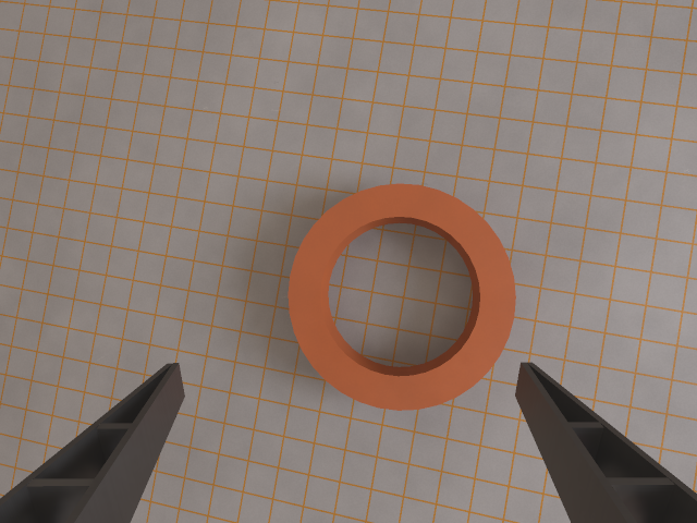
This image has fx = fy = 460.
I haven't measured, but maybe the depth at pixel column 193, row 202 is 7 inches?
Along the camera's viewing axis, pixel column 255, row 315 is 10 inches out.
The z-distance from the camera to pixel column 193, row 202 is 10 inches.
